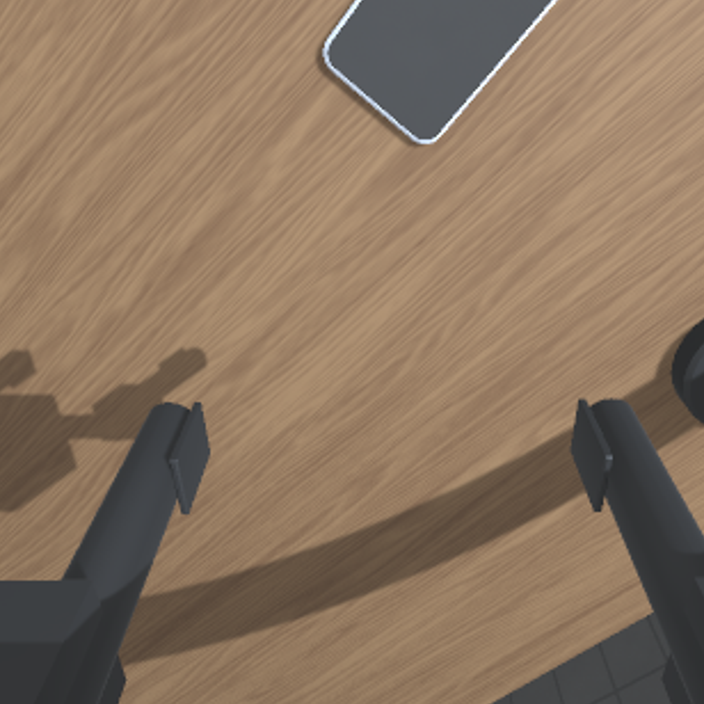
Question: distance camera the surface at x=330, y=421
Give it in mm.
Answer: around 429 millimetres

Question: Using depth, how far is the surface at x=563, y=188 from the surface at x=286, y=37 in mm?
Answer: around 167 millimetres

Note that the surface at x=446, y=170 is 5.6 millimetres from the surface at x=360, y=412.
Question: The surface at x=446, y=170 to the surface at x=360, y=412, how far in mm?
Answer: It looks closer to 170 millimetres, so I'd double-check that 5.6 millimetres.

